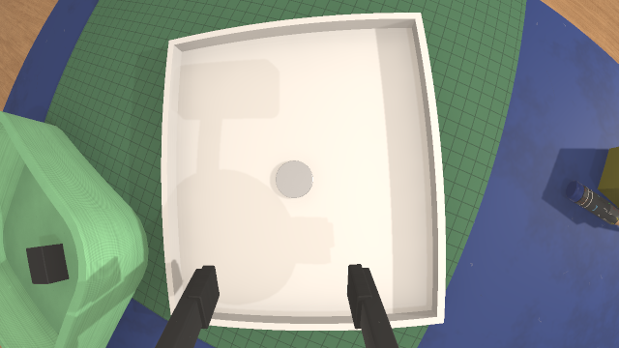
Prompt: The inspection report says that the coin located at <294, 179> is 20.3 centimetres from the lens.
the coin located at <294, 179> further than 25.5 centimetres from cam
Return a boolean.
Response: false

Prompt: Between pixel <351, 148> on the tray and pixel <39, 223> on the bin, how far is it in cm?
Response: 29.6 centimetres

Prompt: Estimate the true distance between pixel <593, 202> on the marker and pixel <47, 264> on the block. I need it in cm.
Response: I get 43.2 centimetres.

